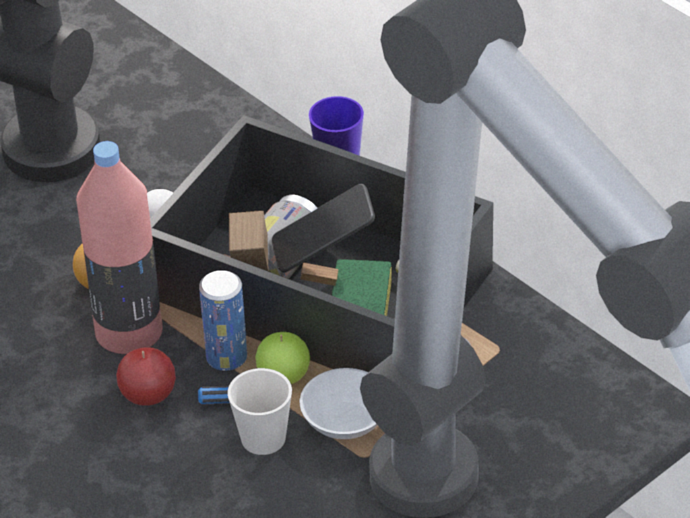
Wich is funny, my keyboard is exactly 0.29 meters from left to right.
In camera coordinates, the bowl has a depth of 3.15 meters.
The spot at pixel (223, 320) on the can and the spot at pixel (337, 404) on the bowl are 0.18 meters apart.
